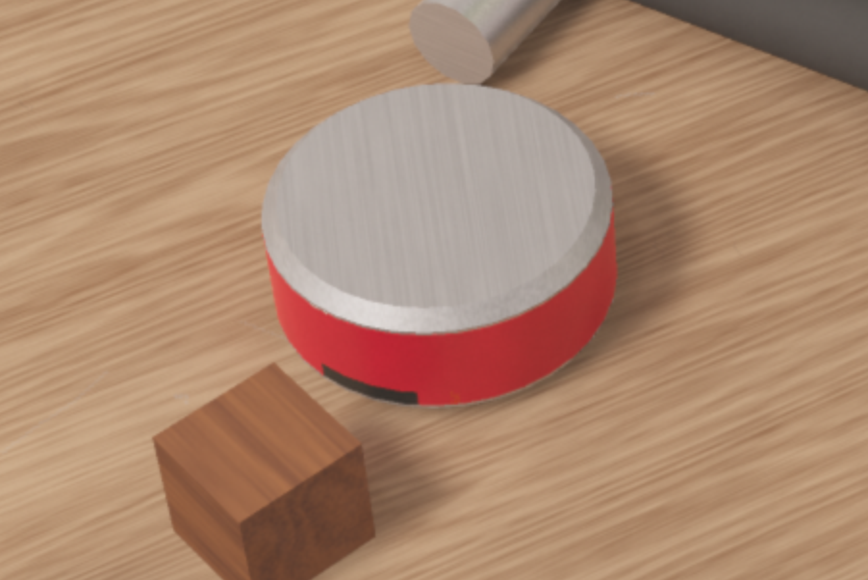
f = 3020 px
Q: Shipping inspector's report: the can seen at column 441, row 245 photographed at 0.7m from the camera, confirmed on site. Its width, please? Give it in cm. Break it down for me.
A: Depth: about 70.0 cm (from the question)
Edge pixels: (268, 260), (612, 231)
Size in the image = sqrt((612 - 268)^2 + (260 - 231)^2) = 345 px
Real size = depth * size in the image / focal length = 70.0 * 345 / 3020 = 8.0 cm
